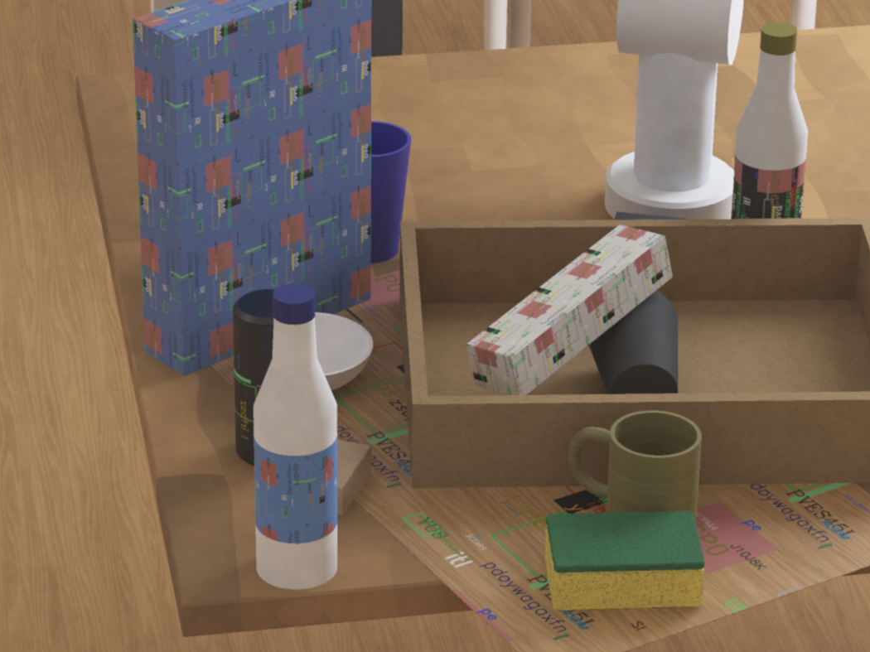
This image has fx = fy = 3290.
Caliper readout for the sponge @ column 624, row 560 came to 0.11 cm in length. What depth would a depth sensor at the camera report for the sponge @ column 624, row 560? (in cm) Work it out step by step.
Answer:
0.11 cm can't be right, so I'll go by the picture.
Physical span ≈ 11.5 cm
Endpoints: (545, 562), (703, 558)
Apparent span = √((703 − 545)² + (562 − 558)²) = 158 px
Depth = focal length × physical span / apparent span = 3290 × 11.5 / 158 = 239.5 cm
